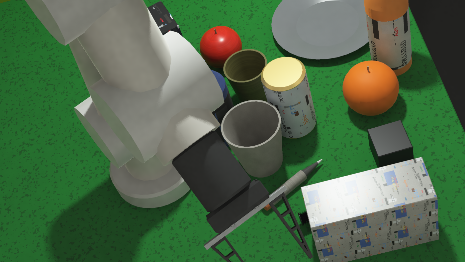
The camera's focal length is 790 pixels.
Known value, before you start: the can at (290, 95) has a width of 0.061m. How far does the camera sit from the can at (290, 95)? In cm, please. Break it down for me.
Physical span ≈ 6.1 cm, as given
Edge pixels: (270, 103), (310, 91)
Span in the image = √((310 − 270)² + (103 − 91)²) = 42 px
Distance = focal length × physical span / span in the image = 790 × 6.1 / 42 = 114.7 cm
